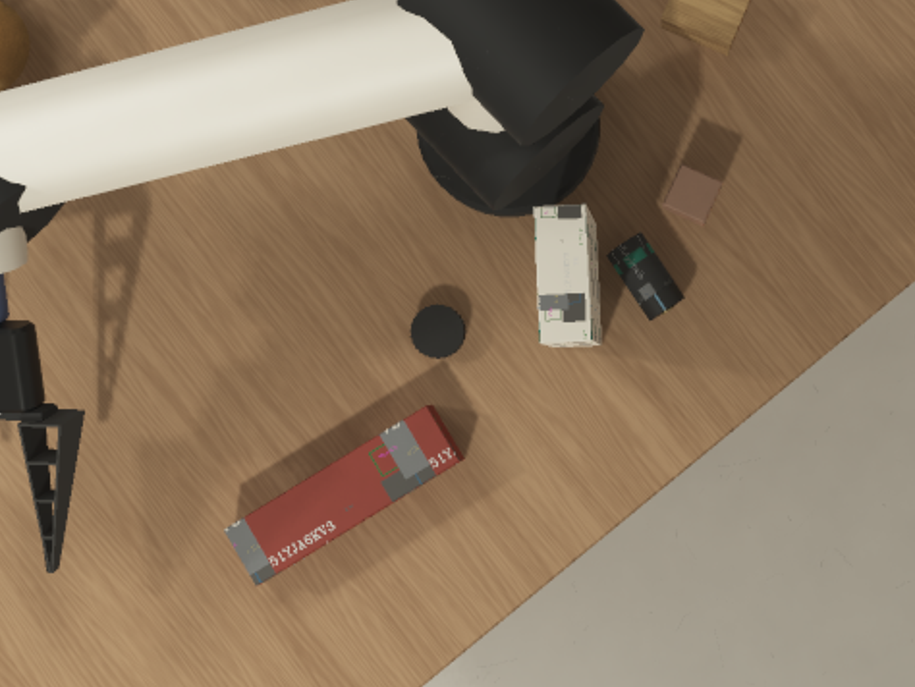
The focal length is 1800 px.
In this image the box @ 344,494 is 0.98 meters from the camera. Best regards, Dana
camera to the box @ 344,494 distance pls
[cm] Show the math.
Depth = 98.0 cm (given)
Answer: 98.0 cm
